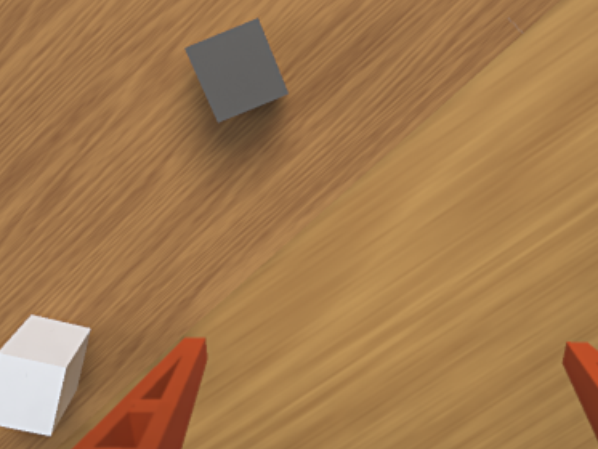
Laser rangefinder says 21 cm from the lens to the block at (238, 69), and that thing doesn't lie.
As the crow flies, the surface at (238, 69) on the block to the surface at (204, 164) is 5.1 cm.
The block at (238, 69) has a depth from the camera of 21 cm.
